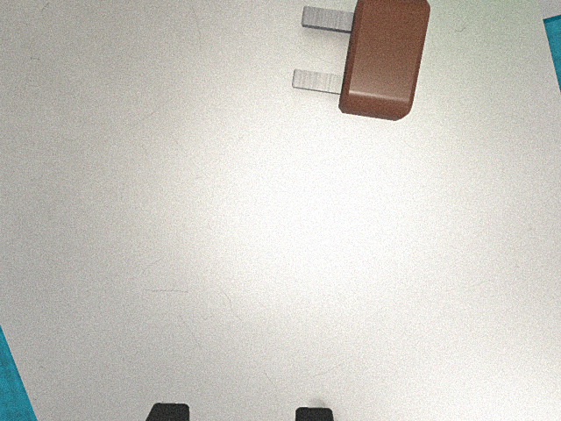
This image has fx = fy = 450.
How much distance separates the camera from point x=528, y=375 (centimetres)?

18.9

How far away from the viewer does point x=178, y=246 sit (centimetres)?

19.1

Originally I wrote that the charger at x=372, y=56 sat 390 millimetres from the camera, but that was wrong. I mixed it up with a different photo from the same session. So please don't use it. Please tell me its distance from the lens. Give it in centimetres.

15.2

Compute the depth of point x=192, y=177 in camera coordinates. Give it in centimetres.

18.7

